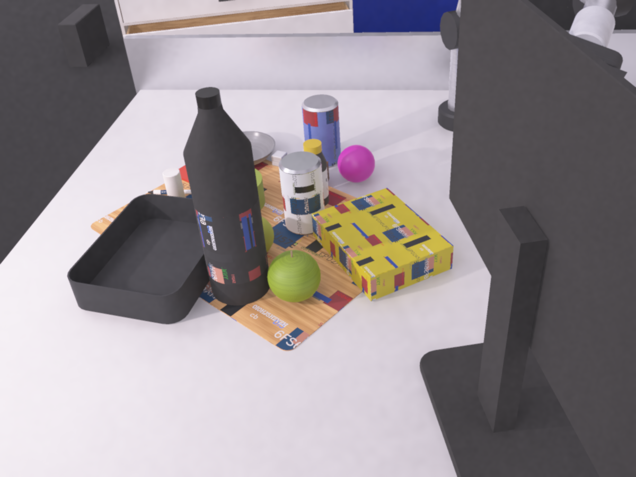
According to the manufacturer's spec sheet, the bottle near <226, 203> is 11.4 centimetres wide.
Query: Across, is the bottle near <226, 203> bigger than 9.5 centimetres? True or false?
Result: True
